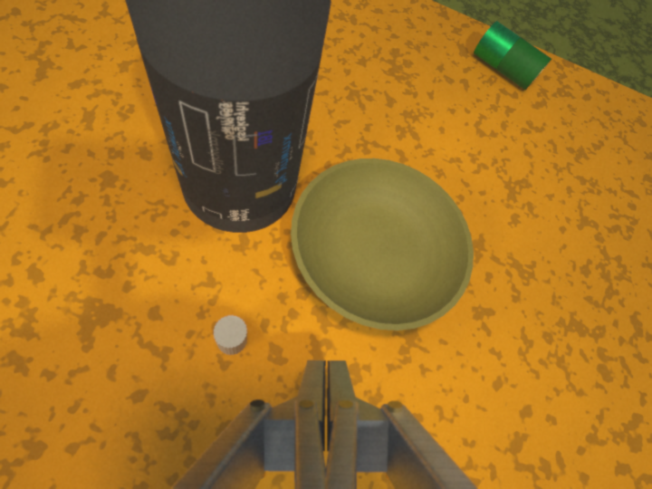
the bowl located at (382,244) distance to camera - 9 in
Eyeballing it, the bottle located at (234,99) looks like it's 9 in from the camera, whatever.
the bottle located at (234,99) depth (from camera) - 5 in
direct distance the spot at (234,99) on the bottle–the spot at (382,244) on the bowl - 5 in
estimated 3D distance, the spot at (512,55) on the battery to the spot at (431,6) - 3 in
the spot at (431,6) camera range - 13 in
